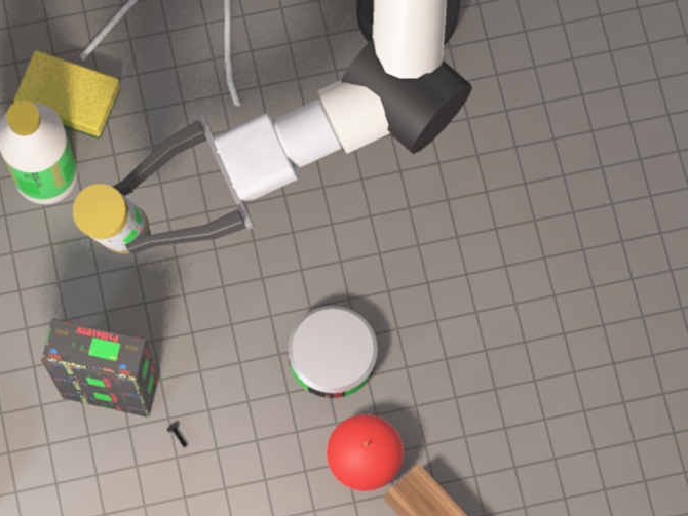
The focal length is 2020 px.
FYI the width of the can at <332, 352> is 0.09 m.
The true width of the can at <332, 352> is 0.09 m.
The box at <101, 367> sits 1.94 m from the camera.
